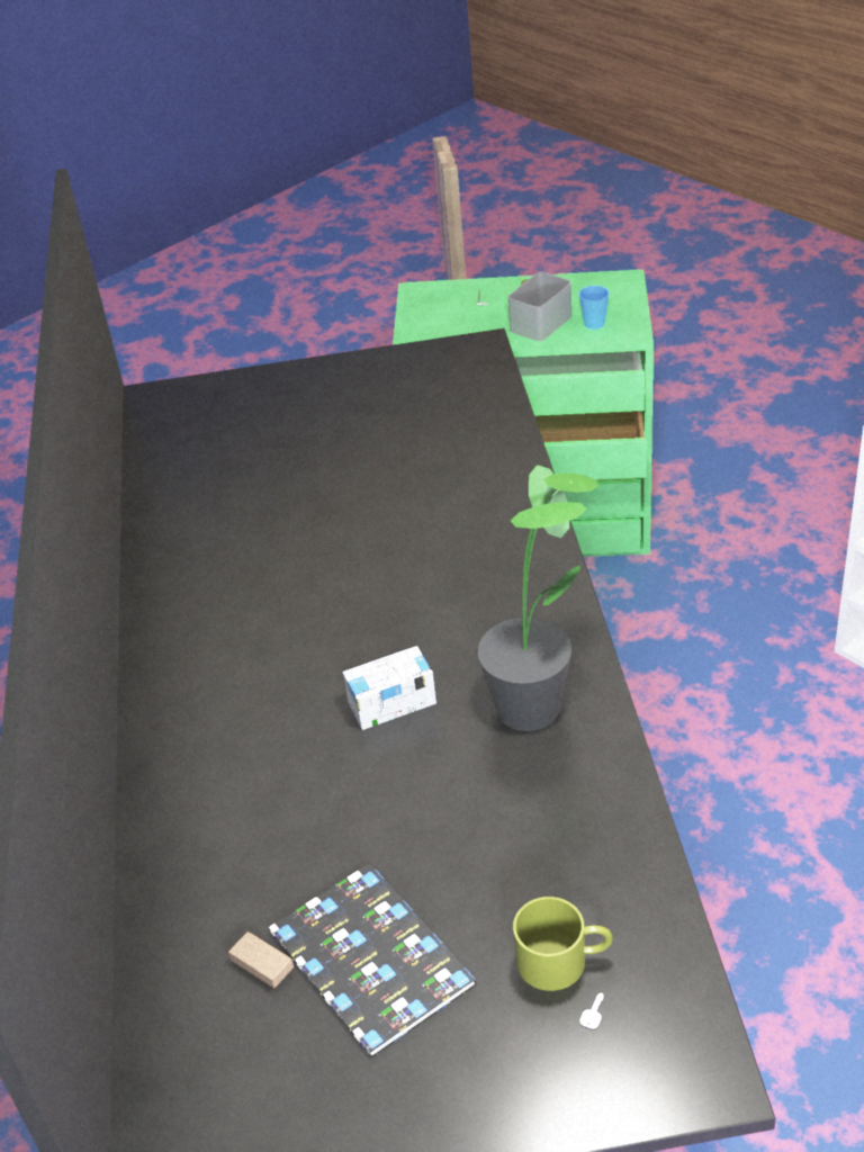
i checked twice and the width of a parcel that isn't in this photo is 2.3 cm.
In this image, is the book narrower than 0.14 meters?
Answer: no
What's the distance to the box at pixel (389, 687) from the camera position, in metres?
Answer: 2.3 meters
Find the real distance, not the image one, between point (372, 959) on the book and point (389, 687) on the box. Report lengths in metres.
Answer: 0.45 meters
